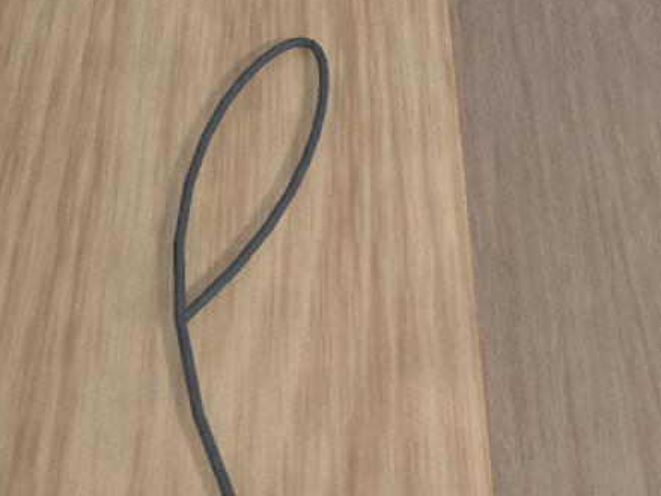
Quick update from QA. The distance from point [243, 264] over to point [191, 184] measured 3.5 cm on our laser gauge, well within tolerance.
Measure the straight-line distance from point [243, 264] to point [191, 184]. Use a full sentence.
Point [243, 264] and point [191, 184] are 3.5 cm apart.
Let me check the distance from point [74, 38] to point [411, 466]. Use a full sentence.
A string stretched from point [74, 38] to point [411, 466] would measure 19.8 cm.
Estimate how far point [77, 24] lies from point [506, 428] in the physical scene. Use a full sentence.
The distance from point [506, 428] to point [77, 24] is 82.6 cm.
